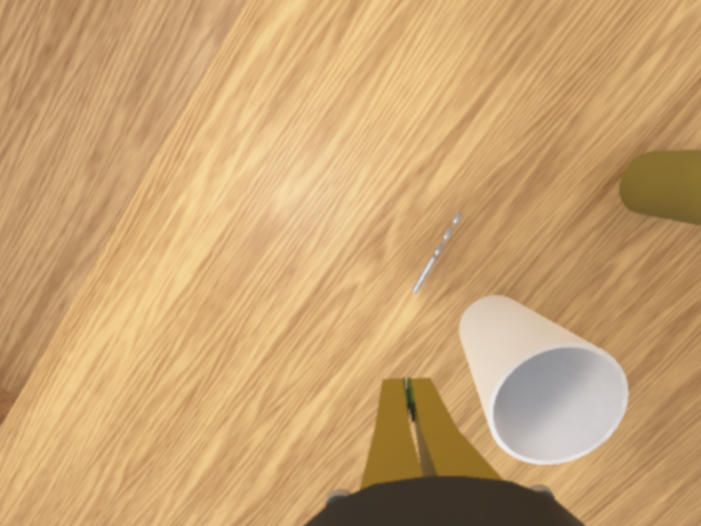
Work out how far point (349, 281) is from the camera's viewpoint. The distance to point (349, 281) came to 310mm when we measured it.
The distance between the lens and point (349, 281) is 310mm.

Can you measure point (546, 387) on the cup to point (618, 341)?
A straight line from point (546, 387) on the cup to point (618, 341) would be 112mm long.

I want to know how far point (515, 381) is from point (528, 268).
Point (515, 381) and point (528, 268) are 95mm apart.

